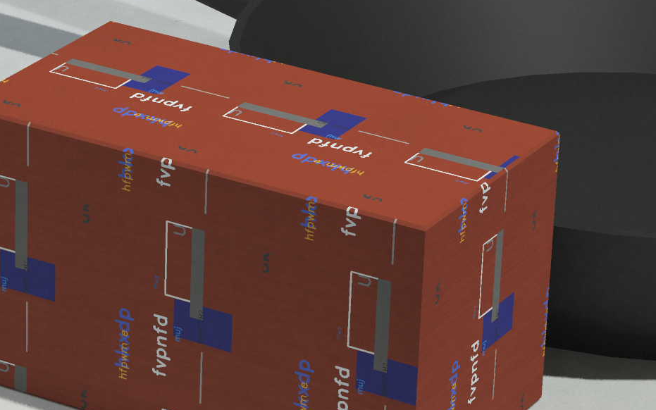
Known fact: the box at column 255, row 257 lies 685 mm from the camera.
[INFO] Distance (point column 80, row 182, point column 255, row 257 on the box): 39 mm
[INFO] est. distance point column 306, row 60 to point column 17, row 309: 142 mm
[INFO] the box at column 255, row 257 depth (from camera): 685 mm
